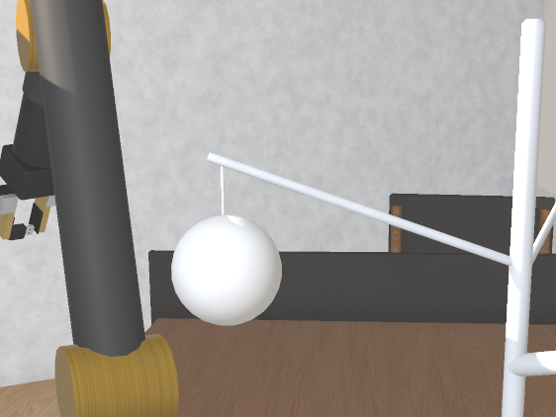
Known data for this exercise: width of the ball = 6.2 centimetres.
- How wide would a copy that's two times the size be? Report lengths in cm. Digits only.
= 12.4
